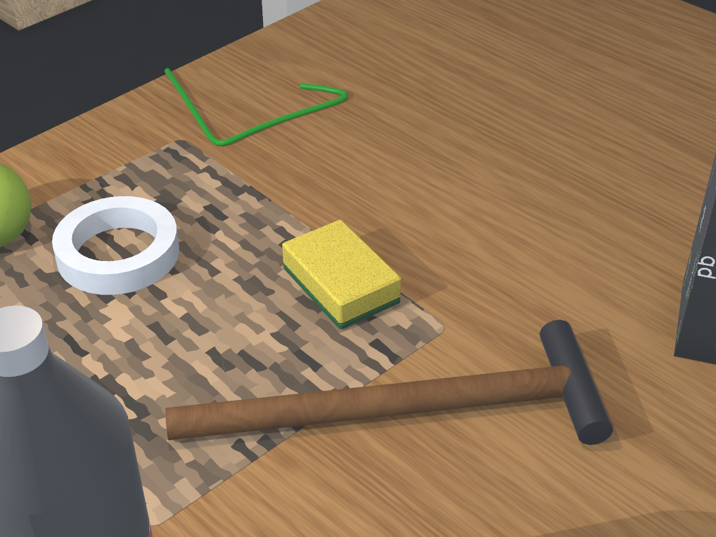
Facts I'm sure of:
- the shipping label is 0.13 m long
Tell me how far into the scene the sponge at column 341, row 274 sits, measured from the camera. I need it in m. 0.954
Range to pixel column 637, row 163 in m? 1.127
